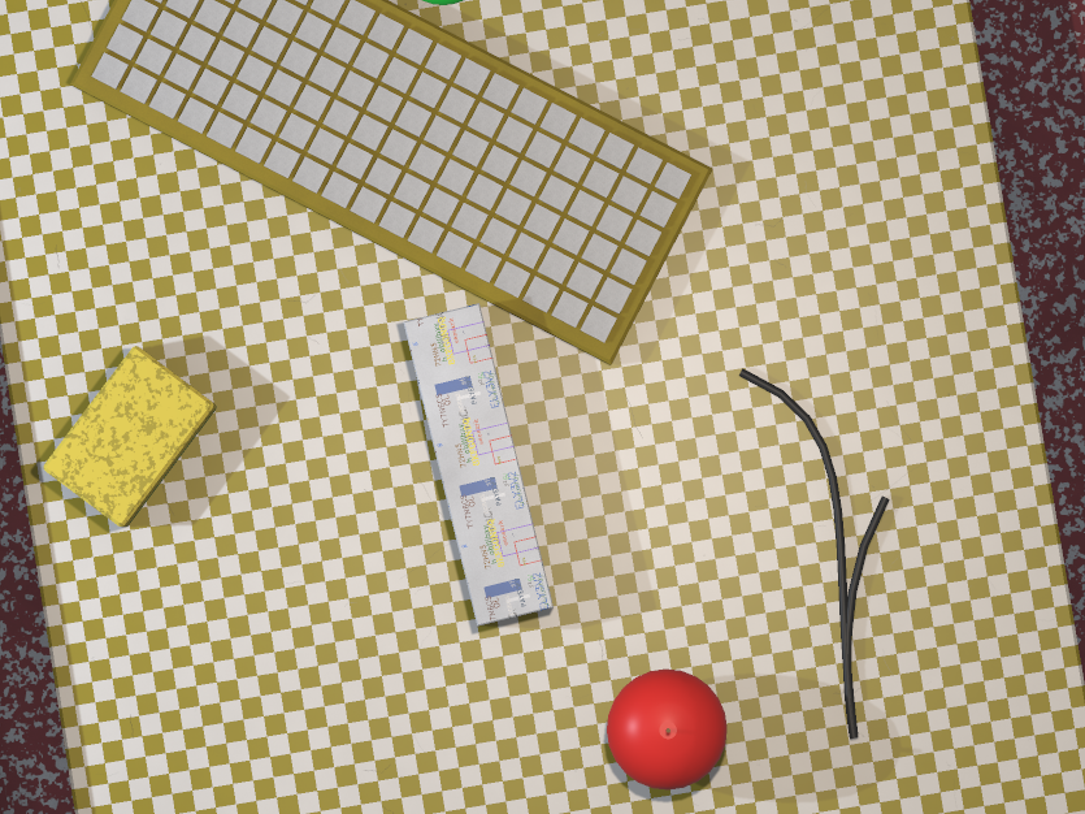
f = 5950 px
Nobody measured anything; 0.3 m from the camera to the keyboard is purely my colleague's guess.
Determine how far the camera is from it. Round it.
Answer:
~3.5 m
